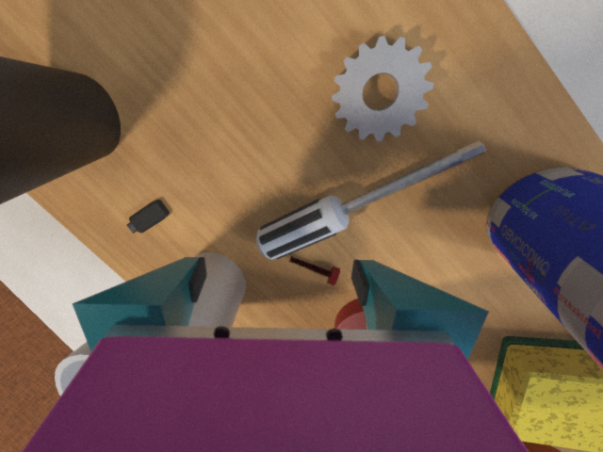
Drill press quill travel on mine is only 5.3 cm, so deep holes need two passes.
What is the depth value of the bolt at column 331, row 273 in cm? 19.1
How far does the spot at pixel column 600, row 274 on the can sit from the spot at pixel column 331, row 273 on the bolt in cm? 11.9
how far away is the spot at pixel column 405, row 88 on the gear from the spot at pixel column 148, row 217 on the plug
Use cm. 17.7
